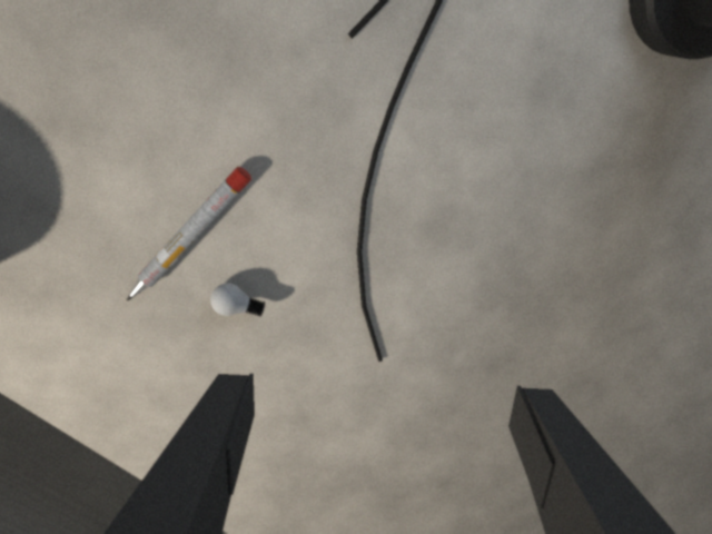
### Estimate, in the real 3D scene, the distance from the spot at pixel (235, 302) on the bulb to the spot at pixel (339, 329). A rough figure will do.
4 in

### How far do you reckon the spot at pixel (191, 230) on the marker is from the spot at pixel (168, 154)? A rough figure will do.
2 in

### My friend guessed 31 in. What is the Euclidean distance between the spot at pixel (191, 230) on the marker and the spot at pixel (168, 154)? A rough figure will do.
2 in

